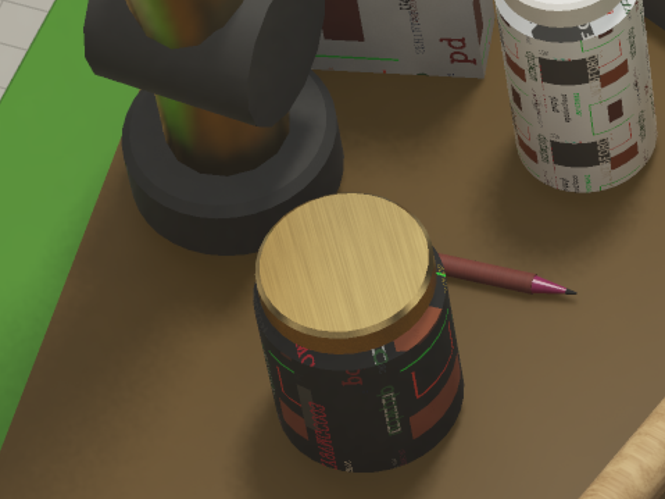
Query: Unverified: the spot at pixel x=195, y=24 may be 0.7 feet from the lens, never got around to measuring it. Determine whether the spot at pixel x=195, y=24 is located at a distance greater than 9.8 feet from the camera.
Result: nope
